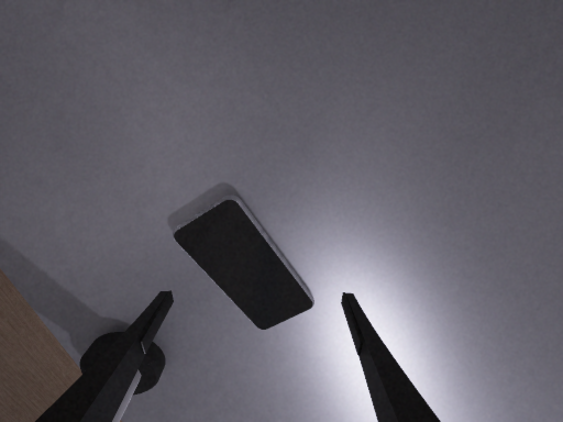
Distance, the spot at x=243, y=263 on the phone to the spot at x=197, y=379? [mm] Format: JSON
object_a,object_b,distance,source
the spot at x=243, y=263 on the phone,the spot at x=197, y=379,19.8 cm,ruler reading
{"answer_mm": 198}
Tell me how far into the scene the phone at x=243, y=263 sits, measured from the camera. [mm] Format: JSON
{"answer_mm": 222}
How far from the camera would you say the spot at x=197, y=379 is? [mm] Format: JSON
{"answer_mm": 302}
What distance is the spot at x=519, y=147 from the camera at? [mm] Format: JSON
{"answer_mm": 192}
